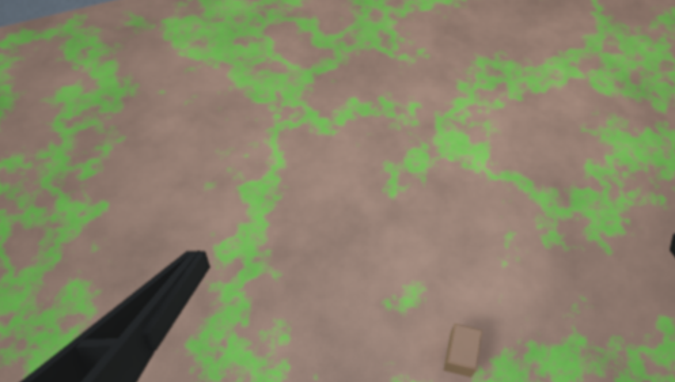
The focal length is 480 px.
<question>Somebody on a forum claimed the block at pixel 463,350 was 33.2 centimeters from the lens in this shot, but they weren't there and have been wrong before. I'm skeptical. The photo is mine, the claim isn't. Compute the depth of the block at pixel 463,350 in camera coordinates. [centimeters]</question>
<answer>29.4 centimeters</answer>
